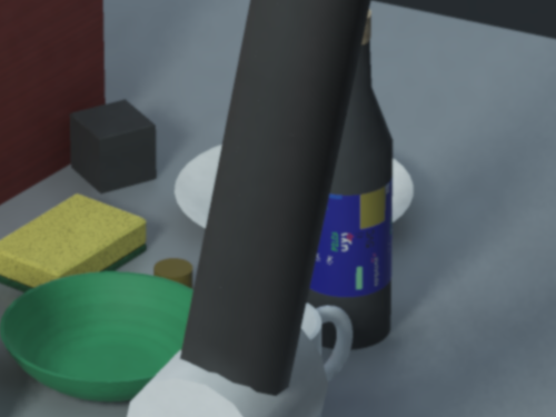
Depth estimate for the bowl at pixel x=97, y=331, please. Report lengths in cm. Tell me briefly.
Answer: It's roughly 315 cm from the lens.
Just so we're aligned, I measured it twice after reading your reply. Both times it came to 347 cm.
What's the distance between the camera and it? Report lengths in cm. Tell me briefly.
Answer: 347 cm, as you mentioned.
